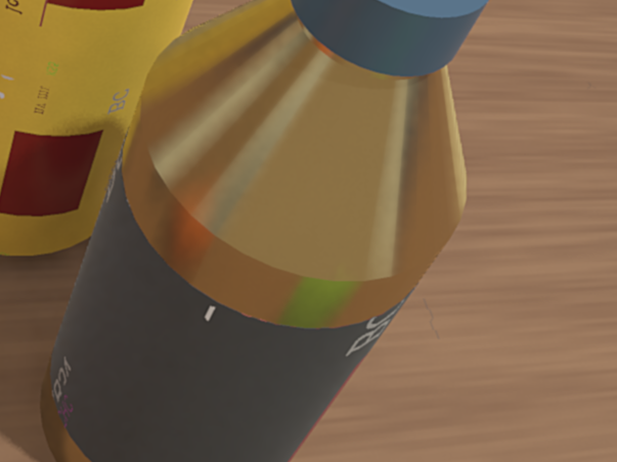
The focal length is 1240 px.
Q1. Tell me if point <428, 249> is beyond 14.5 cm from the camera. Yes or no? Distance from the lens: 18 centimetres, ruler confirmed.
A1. yes

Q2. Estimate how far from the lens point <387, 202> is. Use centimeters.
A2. 17.1 cm

